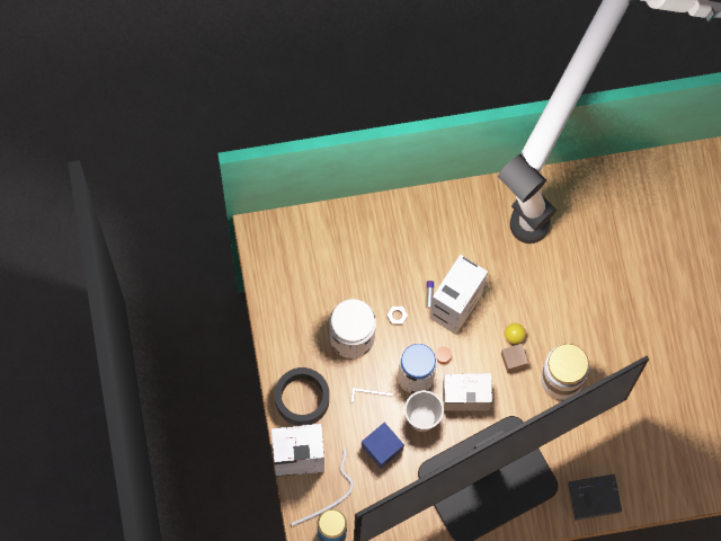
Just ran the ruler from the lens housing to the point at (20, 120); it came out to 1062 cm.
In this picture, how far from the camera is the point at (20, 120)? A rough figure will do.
1062 cm
